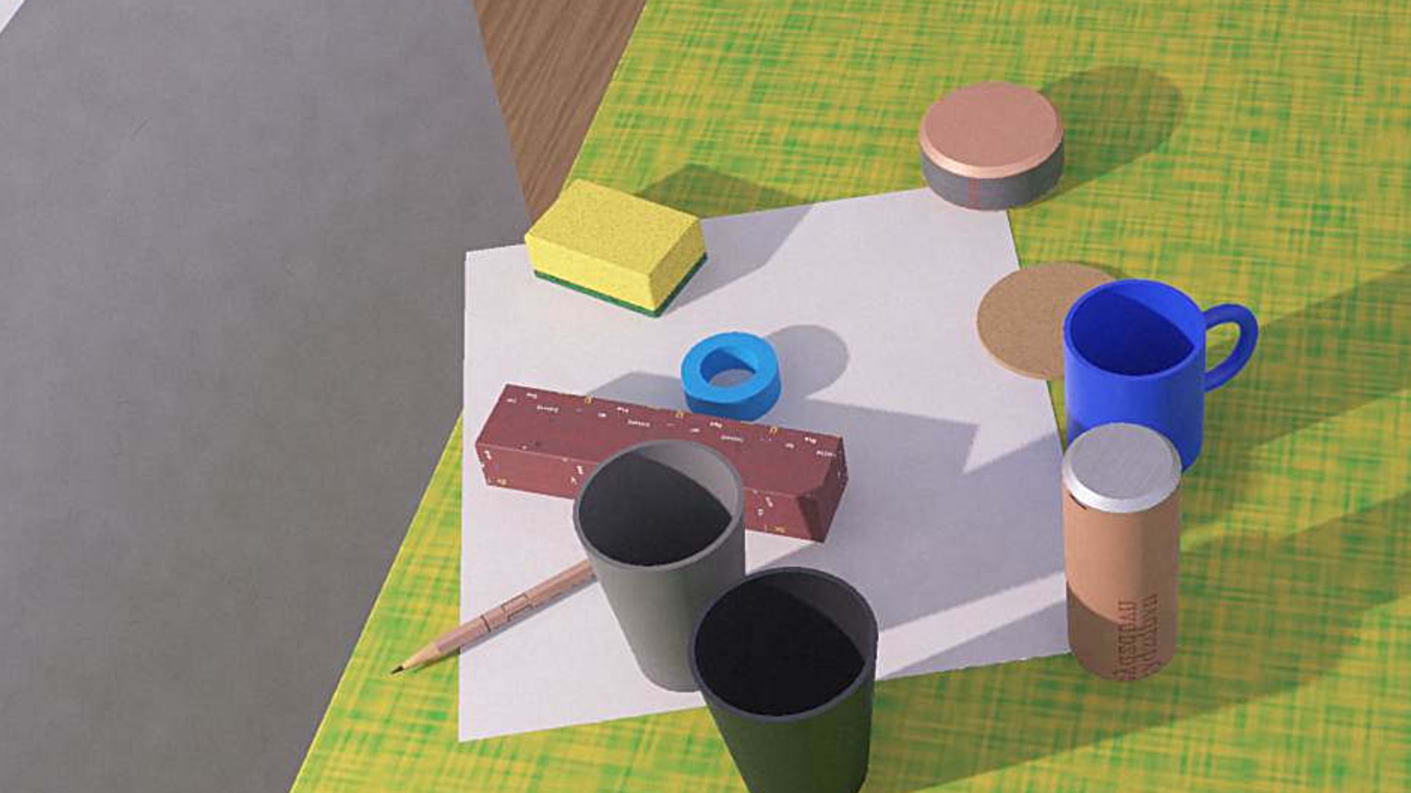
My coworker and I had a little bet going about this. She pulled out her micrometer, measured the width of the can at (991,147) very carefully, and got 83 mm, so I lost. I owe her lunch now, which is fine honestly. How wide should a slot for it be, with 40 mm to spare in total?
123 mm
